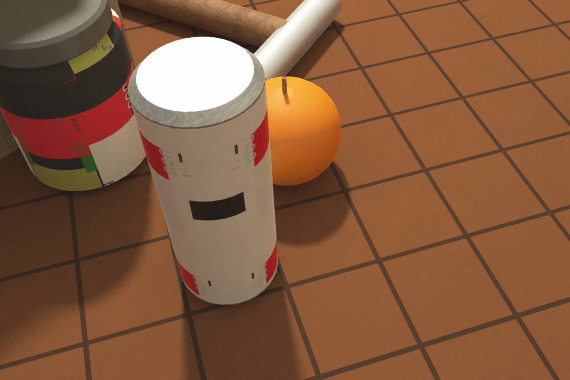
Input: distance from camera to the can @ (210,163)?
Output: 23.6 centimetres
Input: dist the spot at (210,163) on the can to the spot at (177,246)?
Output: 7.1 centimetres
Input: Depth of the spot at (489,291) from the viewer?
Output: 32.2 centimetres
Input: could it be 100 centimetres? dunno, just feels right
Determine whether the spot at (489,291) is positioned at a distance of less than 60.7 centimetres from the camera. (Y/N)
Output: Y
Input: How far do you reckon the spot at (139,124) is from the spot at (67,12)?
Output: 11.2 centimetres
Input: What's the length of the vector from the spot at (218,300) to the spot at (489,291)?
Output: 14.1 centimetres
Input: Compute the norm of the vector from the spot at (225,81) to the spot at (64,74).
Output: 11.8 centimetres
